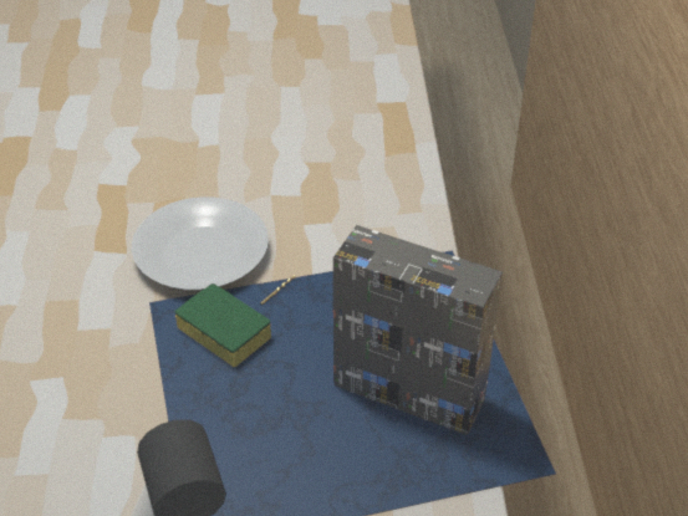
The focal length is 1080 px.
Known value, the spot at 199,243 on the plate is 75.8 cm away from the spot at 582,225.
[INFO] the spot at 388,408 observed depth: 101.5 cm
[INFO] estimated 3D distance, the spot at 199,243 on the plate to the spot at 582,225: 75.8 cm
